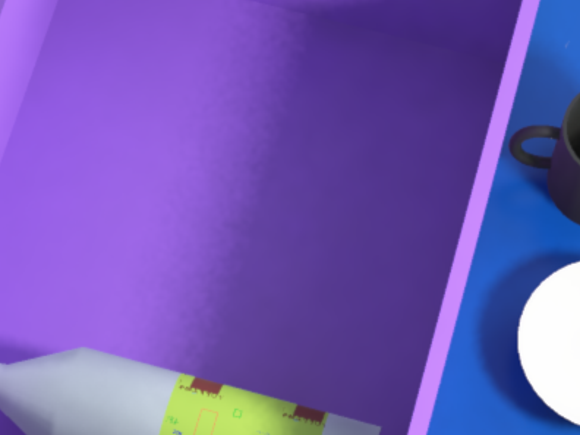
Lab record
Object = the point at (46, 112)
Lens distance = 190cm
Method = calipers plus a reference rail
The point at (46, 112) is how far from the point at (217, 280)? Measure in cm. 21cm
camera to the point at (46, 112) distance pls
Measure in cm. No need to estimate: it's 190cm.
